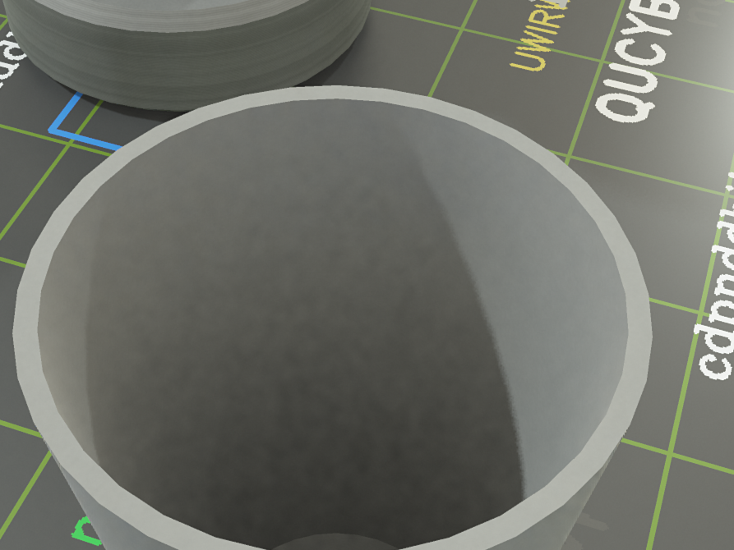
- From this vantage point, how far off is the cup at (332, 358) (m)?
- The cup at (332, 358) has a depth from the camera of 0.219 m.
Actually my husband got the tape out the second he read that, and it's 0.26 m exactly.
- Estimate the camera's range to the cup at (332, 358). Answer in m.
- The cup at (332, 358) has a depth from the camera of 0.26 m.
